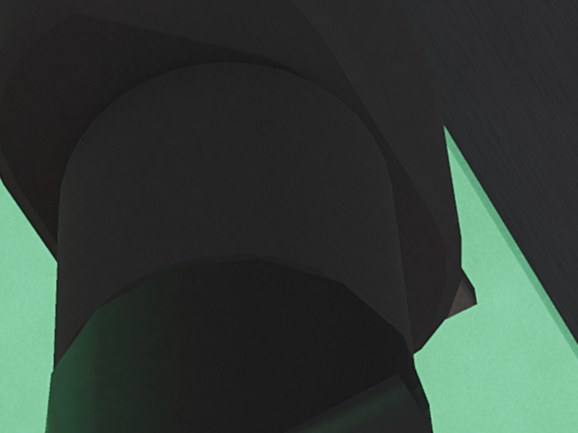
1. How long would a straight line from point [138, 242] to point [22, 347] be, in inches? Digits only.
16.5
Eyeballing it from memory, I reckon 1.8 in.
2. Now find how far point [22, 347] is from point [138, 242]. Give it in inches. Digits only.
16.5
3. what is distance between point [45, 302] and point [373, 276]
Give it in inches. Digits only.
16.6
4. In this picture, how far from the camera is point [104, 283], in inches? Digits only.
17.6
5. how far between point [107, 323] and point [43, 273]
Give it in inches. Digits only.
17
